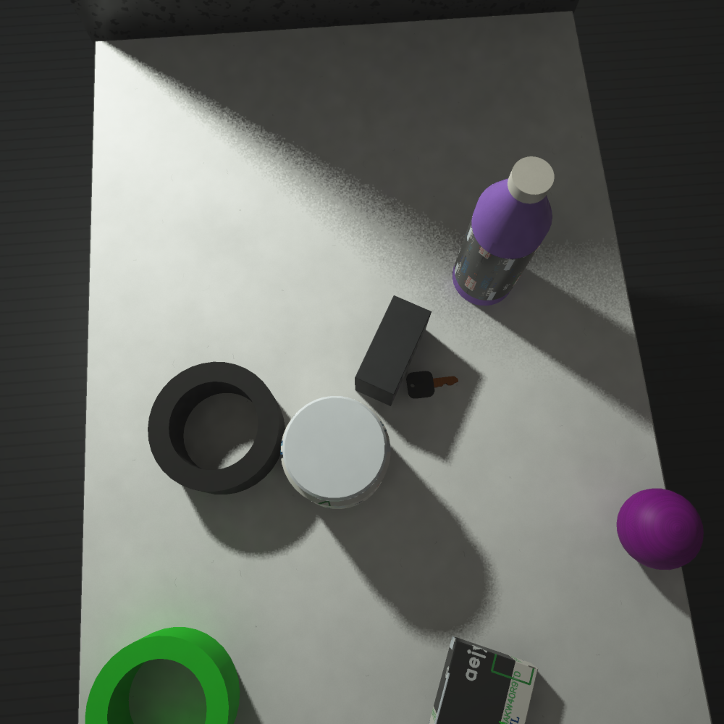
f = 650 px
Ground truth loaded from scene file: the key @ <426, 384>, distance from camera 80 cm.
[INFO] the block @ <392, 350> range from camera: 74.2 cm
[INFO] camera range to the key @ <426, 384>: 80 cm
